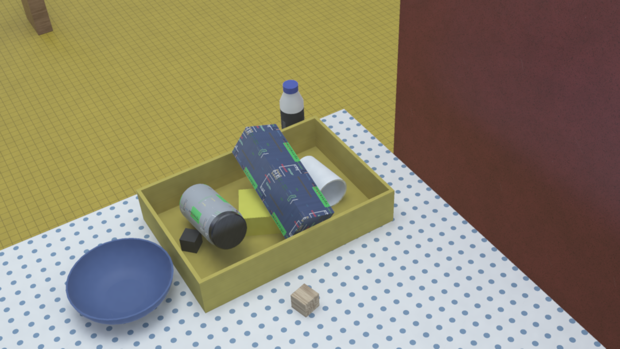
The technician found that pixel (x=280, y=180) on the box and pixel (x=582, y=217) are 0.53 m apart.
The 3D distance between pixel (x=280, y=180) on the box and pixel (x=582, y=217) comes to 0.53 m.
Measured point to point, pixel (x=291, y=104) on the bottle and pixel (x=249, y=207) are 0.25 m apart.
